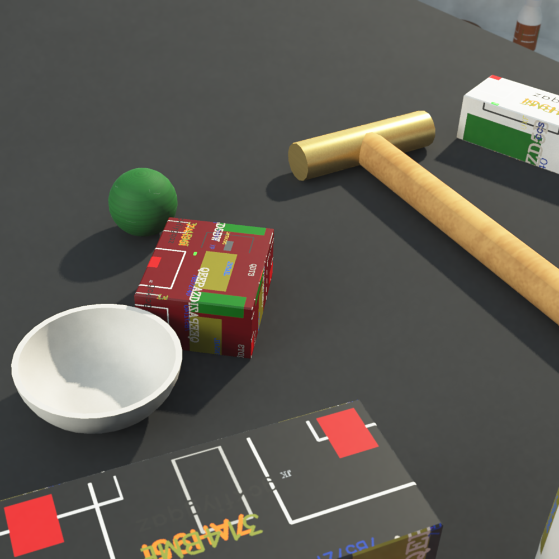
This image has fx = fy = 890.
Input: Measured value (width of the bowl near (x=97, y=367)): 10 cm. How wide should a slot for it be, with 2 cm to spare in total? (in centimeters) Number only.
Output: 12
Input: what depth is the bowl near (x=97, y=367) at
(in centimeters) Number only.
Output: 58.4
